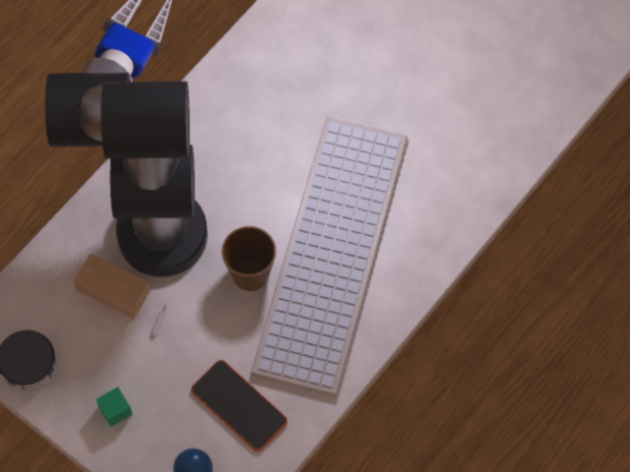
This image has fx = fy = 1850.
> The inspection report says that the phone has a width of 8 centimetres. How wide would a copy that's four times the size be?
It works out to 32 centimetres.
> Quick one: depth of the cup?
The depth is 329 centimetres.
